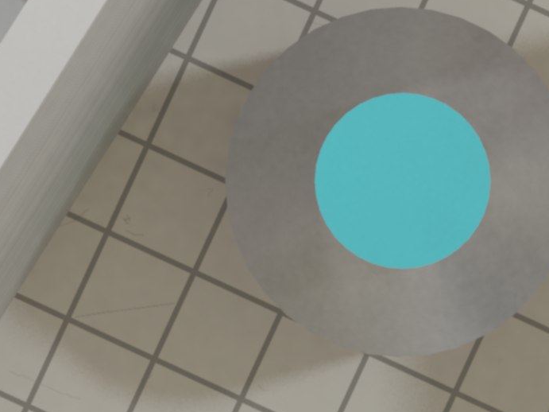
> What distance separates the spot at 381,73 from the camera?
It's about 0.572 m away.
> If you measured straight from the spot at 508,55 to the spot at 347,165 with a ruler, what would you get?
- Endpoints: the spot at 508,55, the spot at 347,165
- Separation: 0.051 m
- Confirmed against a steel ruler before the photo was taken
It comes to 0.051 m.
